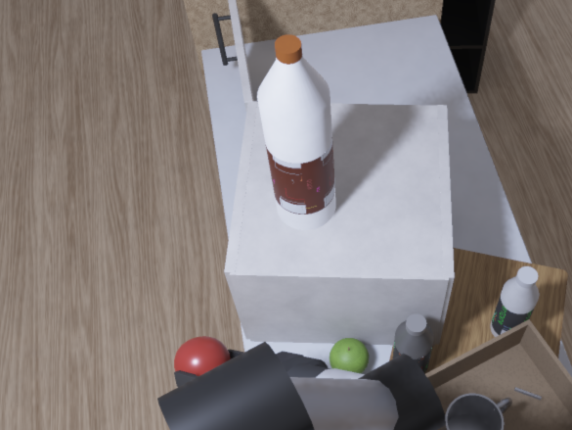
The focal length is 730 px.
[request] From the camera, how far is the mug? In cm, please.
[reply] Maybe 113.4 centimetres.
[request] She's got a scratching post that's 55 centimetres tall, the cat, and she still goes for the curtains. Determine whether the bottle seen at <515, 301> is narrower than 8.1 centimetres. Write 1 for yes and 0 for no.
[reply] 1
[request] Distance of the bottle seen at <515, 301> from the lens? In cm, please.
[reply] I'd estimate 110.1 centimetres.
